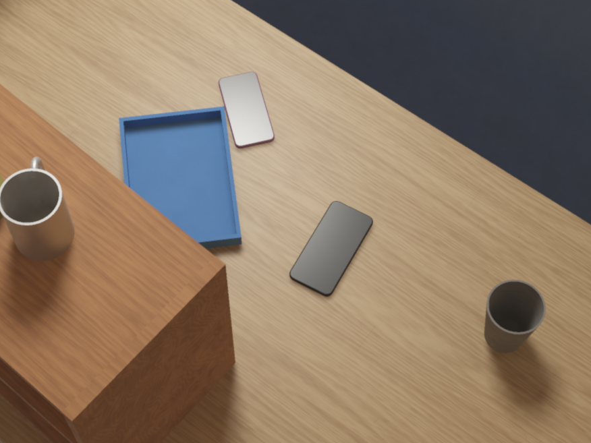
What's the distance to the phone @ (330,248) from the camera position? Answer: 1.98 m.
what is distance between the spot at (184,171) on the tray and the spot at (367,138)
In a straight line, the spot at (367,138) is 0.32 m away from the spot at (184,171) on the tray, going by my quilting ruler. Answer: 0.32 m.
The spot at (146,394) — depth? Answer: 1.66 m.
